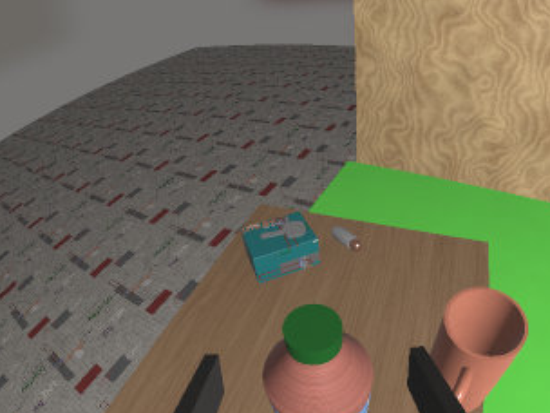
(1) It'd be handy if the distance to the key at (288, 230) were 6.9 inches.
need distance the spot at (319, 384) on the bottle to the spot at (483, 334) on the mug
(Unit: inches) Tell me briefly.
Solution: 7.1 inches
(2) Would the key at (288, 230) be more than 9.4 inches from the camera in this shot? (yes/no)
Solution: Yes
